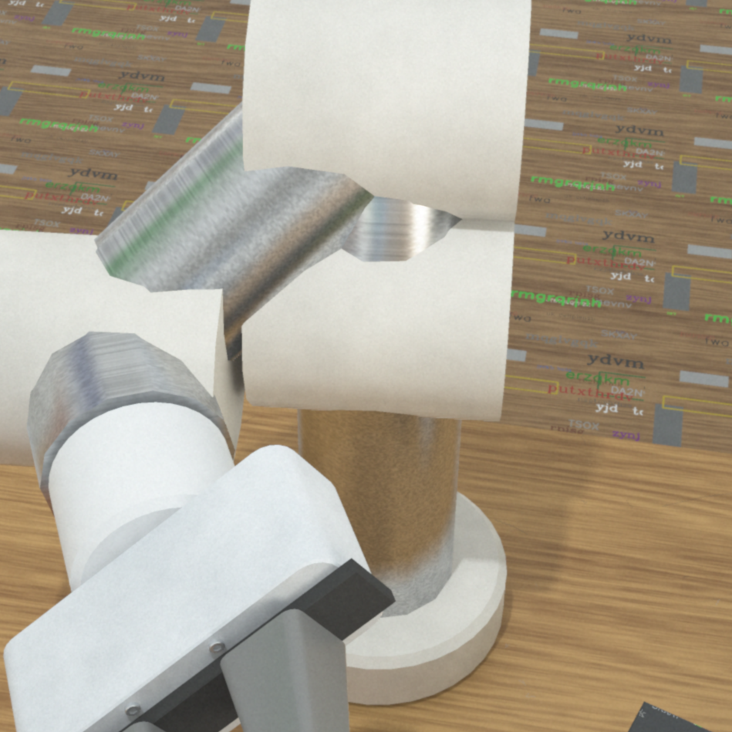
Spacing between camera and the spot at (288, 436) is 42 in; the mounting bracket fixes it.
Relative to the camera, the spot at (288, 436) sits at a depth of 42 in.
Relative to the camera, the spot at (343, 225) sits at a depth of 29 in.
